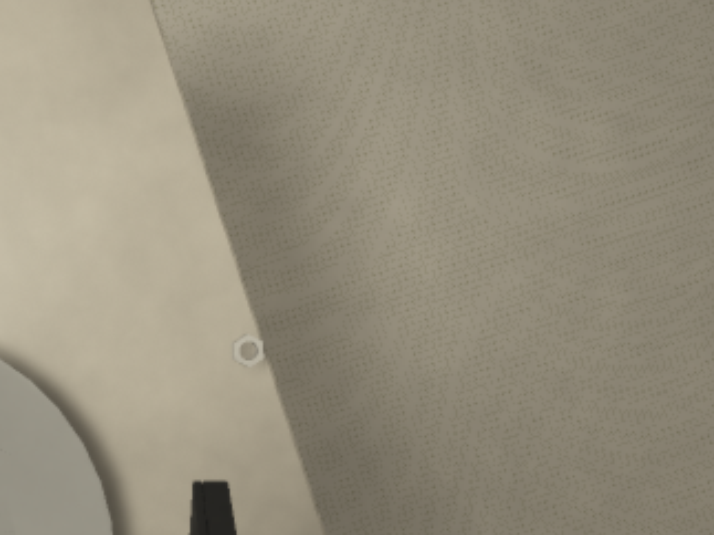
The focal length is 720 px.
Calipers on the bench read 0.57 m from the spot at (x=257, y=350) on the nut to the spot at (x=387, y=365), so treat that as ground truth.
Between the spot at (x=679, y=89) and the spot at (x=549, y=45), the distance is 0.17 m.
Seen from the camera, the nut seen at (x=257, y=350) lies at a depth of 0.32 m.
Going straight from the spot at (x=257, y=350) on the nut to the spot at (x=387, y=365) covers 0.57 m.
